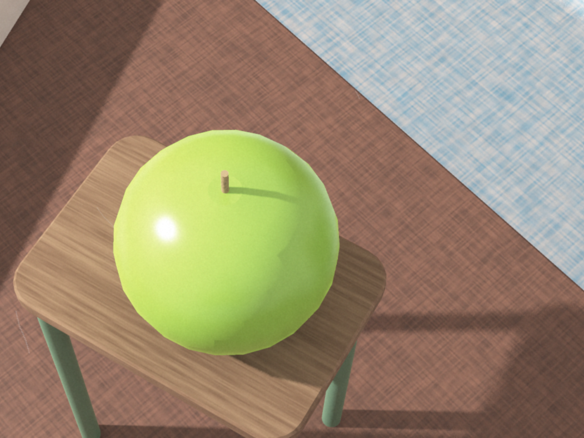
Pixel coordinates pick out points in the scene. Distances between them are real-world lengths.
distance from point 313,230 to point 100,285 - 9.5 cm
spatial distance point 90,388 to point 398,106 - 112.6 cm
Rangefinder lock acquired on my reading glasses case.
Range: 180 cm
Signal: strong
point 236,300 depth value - 37.2 cm
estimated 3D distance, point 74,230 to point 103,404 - 16.7 cm
